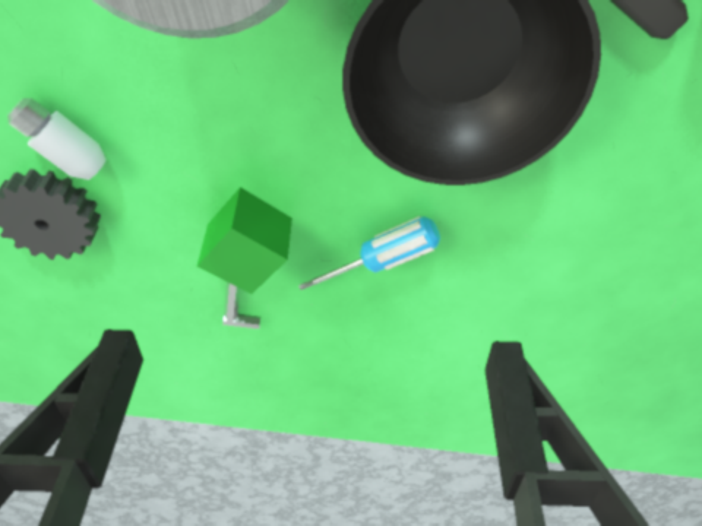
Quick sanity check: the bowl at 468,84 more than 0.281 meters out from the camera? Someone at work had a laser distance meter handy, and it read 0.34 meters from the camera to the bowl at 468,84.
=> Yes
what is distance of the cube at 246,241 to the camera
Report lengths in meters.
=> The depth is 0.374 meters.
